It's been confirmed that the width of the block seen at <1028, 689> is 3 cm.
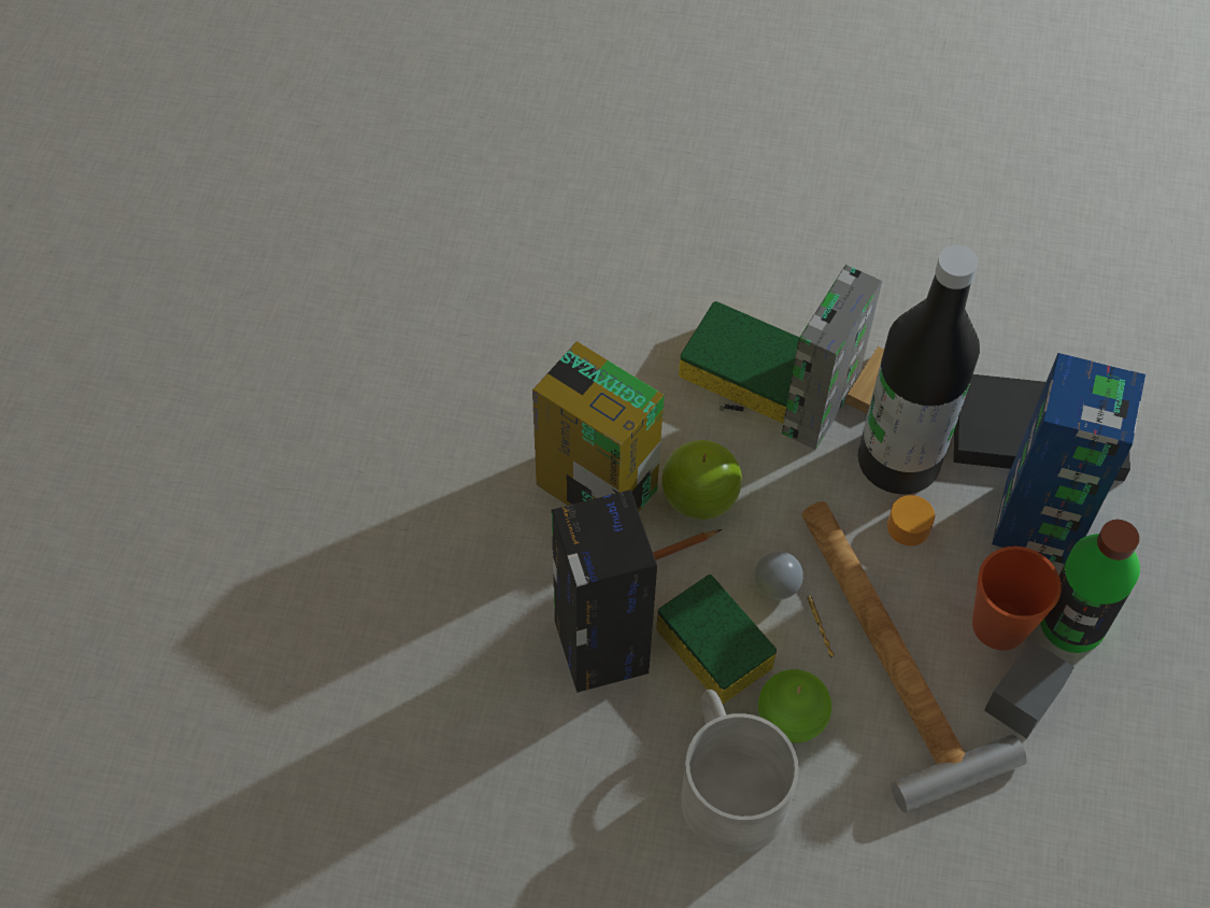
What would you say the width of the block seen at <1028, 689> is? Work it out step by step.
True size ≈ 3.0 cm (as stated)
There's nothing to calculate: the width is 3.0 cm.
